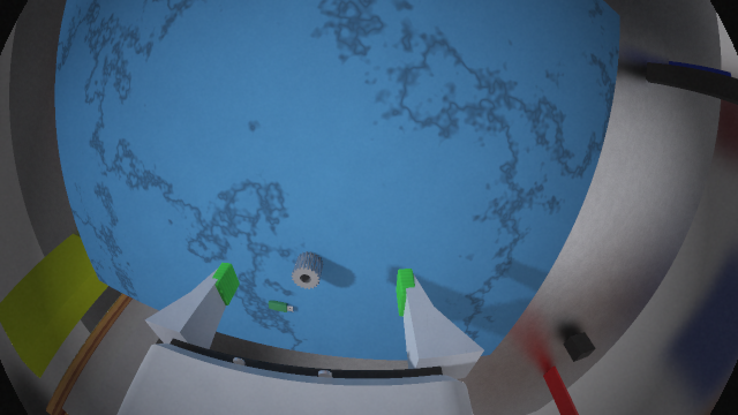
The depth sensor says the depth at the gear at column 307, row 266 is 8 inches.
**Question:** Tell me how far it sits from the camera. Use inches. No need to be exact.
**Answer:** 8 inches.

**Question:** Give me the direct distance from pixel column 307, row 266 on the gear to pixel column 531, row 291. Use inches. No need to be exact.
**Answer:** 11 inches.

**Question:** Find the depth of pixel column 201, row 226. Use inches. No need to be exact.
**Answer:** 8 inches.

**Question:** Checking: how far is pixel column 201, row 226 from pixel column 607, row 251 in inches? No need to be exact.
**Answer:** 86 inches.

